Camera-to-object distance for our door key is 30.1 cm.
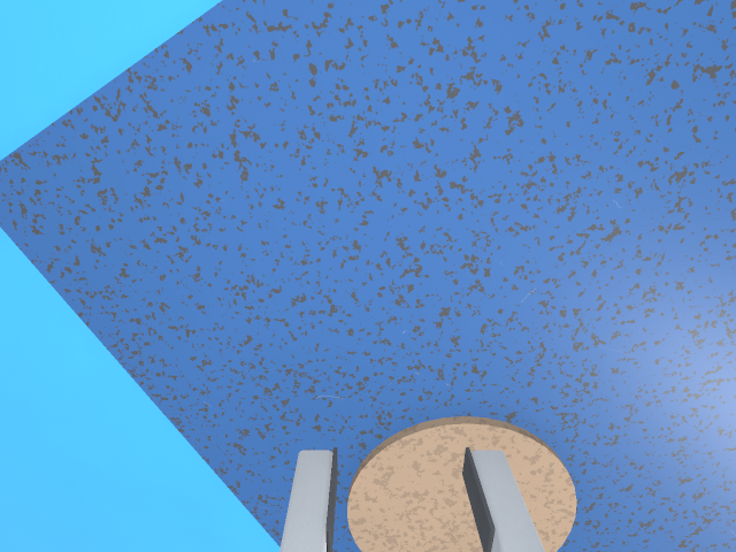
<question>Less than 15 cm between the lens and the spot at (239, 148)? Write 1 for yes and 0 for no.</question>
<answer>1</answer>
